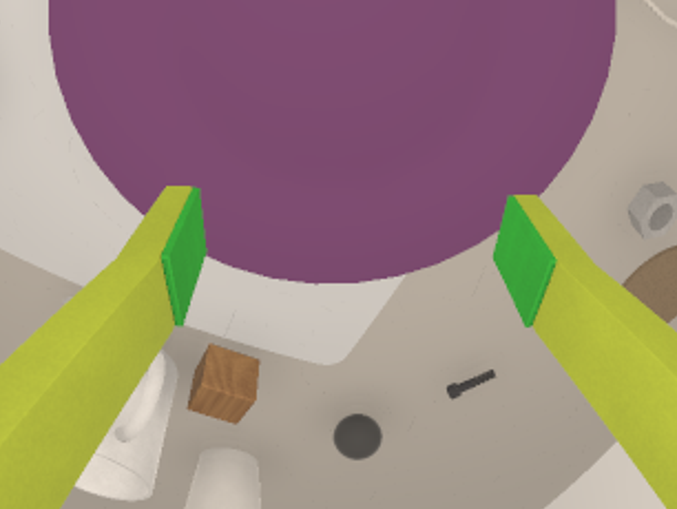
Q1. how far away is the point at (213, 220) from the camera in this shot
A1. 0.238m

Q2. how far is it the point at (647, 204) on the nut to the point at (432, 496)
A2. 0.438m

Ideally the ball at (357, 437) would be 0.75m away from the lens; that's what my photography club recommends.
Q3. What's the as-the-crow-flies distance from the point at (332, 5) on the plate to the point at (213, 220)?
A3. 0.123m

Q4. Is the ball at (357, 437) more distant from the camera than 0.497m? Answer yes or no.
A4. no

